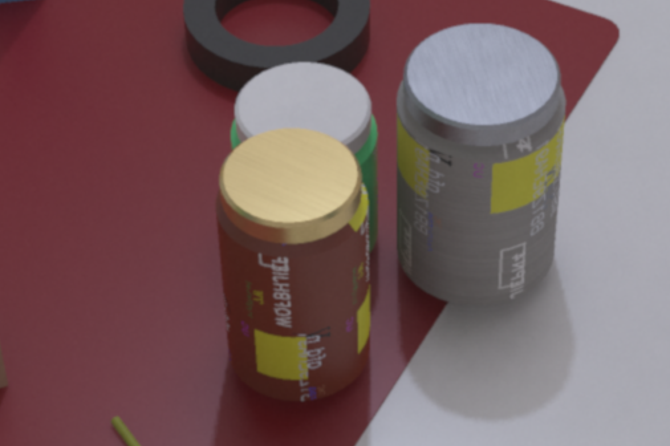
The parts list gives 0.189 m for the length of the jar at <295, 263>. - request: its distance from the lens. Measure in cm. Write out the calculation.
Real span = 18.9 cm (from the question)
Edge pixels: (286, 129), (304, 399)
Span in pixels = √((304 − 286)² + (399 − 129)²) = 271 px
Focal length ≈ 2220 px
Distance from the camera = focal length × real span ÷ span in pixels = 2220 × 18.9 ÷ 271 = 154.8 cm
